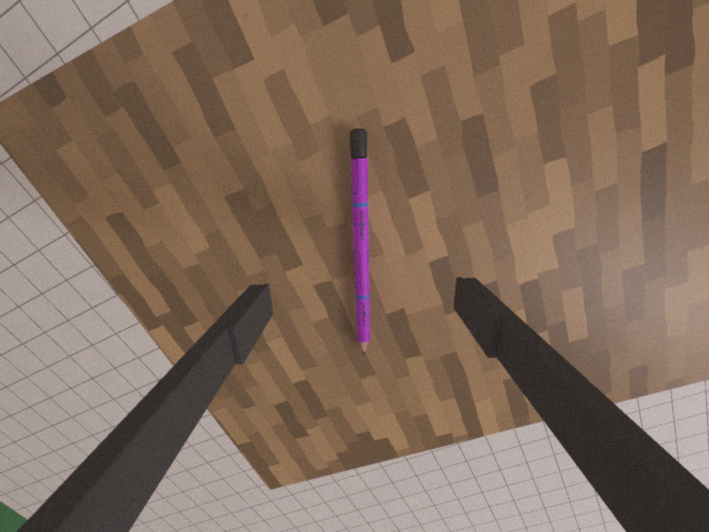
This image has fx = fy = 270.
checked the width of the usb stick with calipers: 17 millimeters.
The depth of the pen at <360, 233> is 146 millimeters.
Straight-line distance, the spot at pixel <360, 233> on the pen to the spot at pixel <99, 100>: 145 millimeters.
